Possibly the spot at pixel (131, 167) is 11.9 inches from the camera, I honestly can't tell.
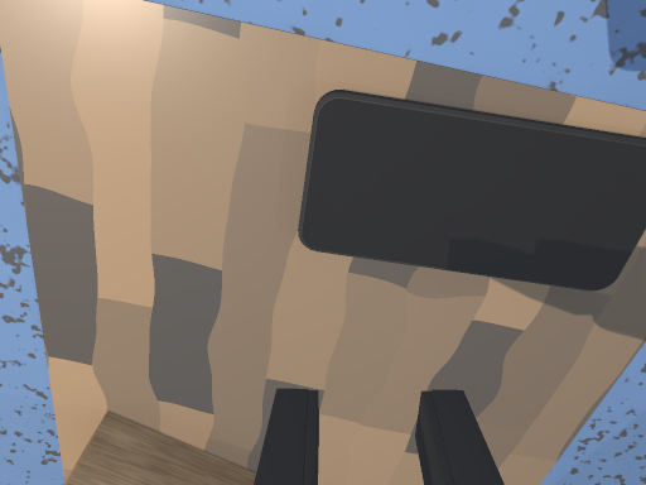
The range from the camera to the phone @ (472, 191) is 7.8 inches.
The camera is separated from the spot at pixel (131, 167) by 8.2 inches.
